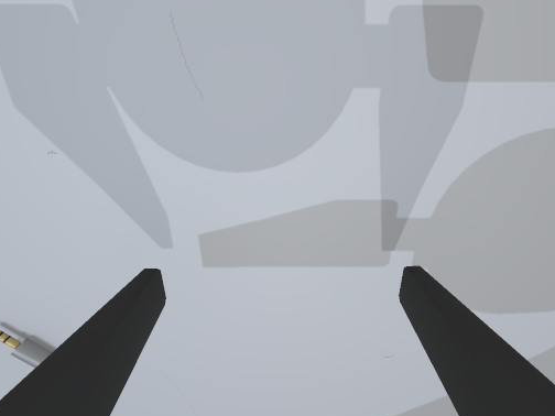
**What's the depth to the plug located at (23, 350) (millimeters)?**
141 millimetres

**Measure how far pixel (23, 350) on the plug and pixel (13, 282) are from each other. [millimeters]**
34 millimetres

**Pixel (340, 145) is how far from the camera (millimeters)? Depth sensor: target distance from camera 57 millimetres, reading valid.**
57 millimetres

